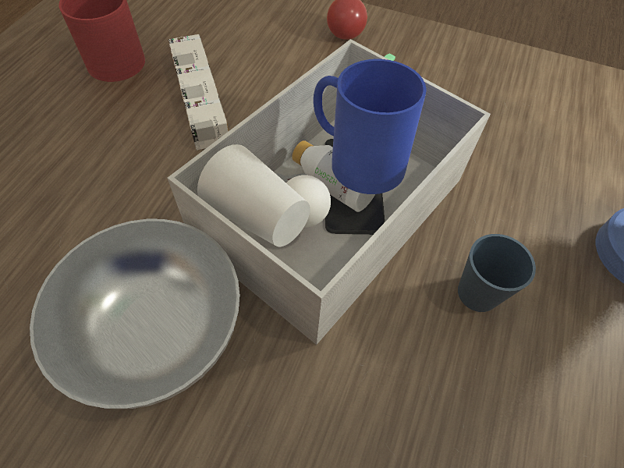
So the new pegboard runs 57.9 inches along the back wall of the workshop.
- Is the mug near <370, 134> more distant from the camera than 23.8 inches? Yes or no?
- no
